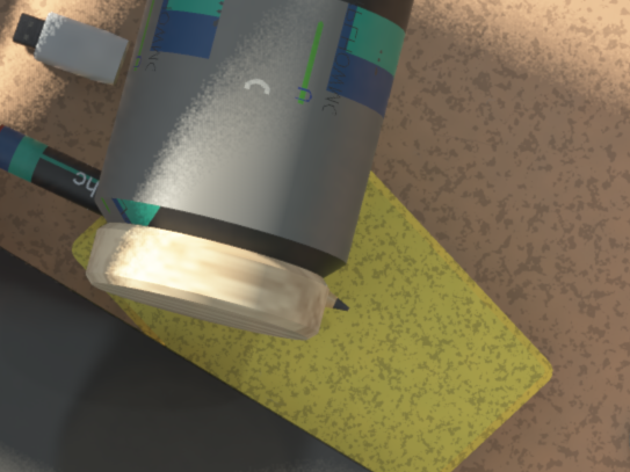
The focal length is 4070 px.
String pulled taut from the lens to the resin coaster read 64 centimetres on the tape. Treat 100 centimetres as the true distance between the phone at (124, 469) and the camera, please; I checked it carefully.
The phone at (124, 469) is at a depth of 100 centimetres.
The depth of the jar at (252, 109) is 96.3 centimetres.
